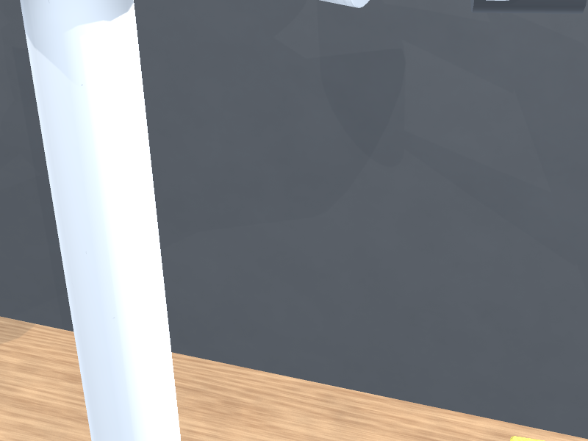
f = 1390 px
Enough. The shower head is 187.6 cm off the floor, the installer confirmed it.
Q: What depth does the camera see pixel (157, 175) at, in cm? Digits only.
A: 143.9
